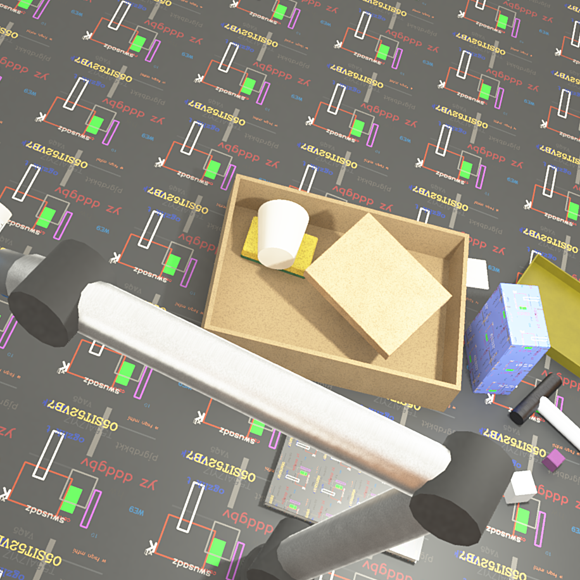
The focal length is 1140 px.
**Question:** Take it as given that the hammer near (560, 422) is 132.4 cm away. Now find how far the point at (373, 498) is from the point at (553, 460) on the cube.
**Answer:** around 42.7 cm

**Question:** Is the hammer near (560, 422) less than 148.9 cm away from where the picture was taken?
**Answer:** yes

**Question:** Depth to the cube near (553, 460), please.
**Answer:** around 129.4 cm

